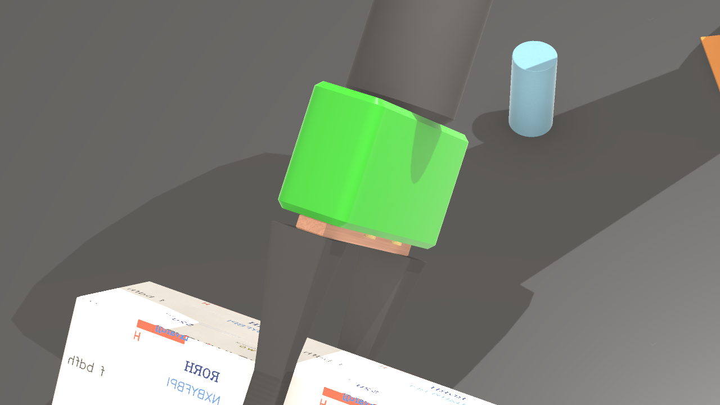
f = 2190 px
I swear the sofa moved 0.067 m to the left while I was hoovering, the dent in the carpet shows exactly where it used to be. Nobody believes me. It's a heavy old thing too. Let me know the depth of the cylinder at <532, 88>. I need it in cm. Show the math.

Actual size ≈ 2.5 cm
Edge pixels: (510, 87), (554, 90)
Size in the image = √((554 − 510)² + (90 − 87)²) = 44 px
Distance = focal length × actual size ÷ size in the image = 2190 × 2.5 ÷ 44 = 124.4 cm
